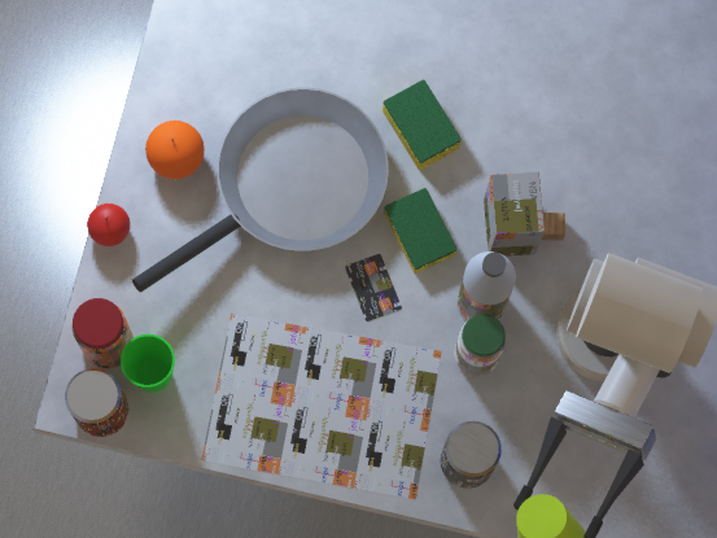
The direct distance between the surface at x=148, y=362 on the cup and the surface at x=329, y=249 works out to 0.3 metres.
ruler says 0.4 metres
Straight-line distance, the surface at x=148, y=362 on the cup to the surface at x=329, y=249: 0.4 metres.
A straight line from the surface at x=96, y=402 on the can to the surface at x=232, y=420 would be 0.3 metres long.
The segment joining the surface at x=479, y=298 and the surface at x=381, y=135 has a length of 0.4 metres.
